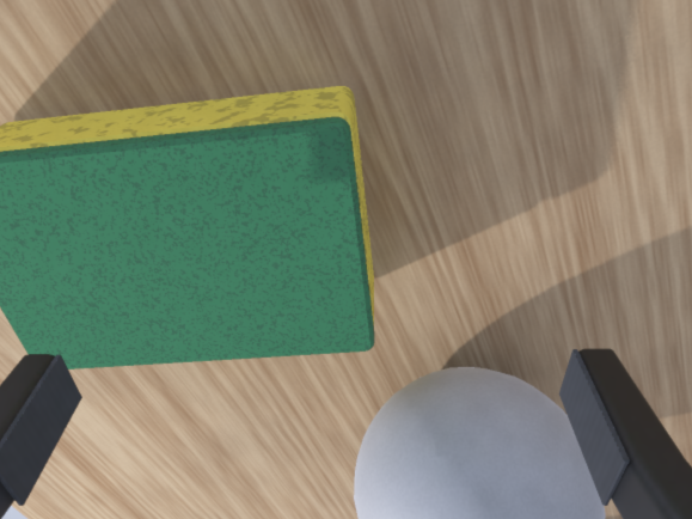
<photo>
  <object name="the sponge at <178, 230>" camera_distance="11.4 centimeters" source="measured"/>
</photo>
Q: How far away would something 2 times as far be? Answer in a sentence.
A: That would be 22.8 centimeters.
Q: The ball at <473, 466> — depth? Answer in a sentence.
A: The depth at the ball at <473, 466> is 12.4 centimeters.
